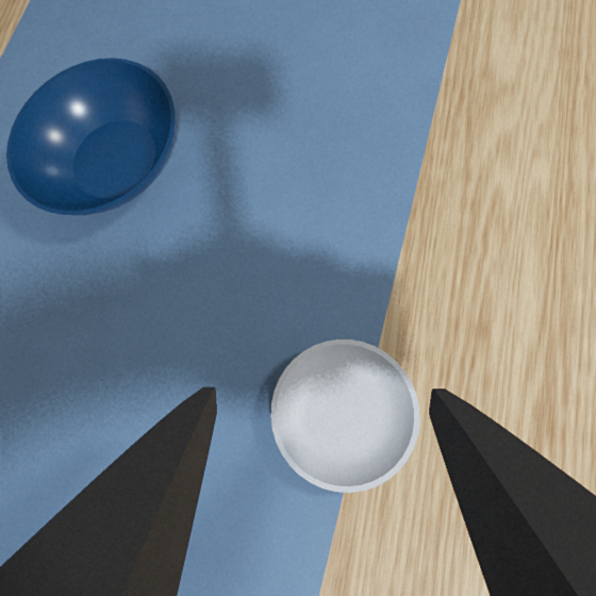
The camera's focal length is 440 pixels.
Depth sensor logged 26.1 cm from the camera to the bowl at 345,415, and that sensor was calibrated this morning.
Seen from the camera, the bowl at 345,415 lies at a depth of 26.1 cm.
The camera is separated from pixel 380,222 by 29.4 cm.
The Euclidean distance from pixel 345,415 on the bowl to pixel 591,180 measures 21.7 cm.
